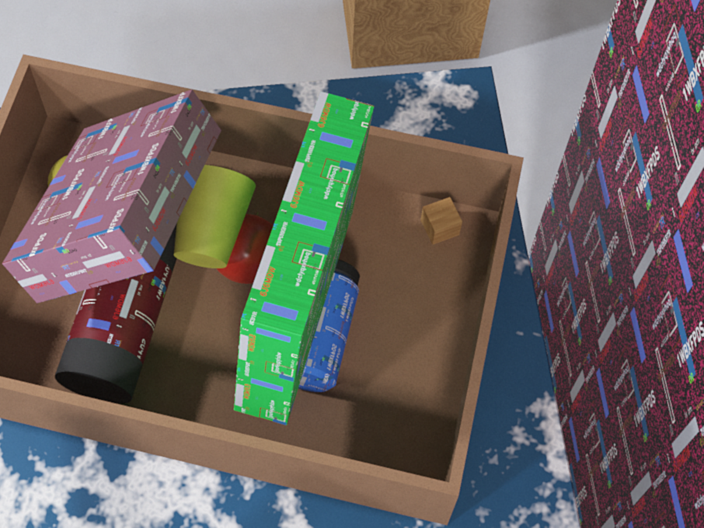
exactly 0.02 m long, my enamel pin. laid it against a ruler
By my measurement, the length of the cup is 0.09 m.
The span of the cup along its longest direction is 0.09 m.
